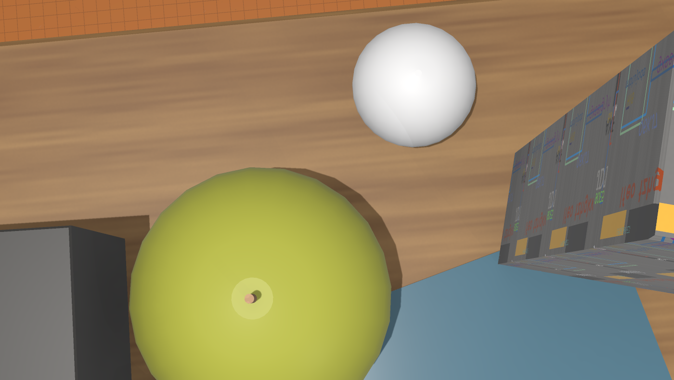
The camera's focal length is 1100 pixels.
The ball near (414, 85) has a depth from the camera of 13 inches.
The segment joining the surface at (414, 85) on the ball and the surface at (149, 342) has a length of 4 inches.
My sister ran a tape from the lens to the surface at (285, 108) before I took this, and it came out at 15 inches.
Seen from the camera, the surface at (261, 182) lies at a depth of 13 inches.
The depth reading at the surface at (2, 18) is 54 inches.
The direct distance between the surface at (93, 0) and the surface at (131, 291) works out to 43 inches.
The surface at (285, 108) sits 15 inches from the camera.
